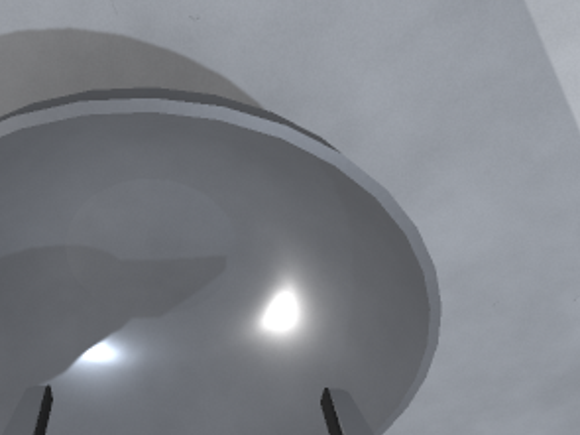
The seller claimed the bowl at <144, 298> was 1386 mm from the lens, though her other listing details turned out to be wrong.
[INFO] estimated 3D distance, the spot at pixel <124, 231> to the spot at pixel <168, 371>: 70 mm
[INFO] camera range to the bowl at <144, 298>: 195 mm
